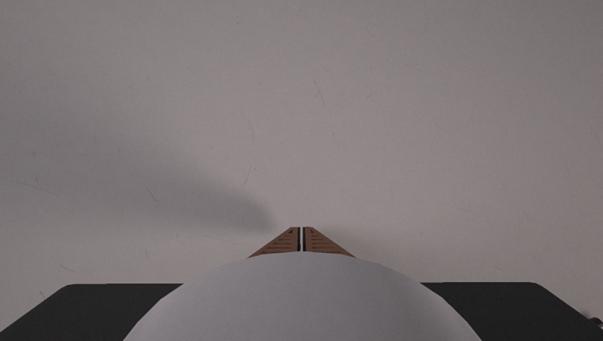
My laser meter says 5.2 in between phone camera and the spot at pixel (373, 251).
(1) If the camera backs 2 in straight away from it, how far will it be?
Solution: Going by the figure you gave, it's 7.2 in.
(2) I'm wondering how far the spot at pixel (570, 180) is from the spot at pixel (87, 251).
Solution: I get 10.1 in.
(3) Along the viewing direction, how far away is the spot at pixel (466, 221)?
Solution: 5.8 in from the camera.
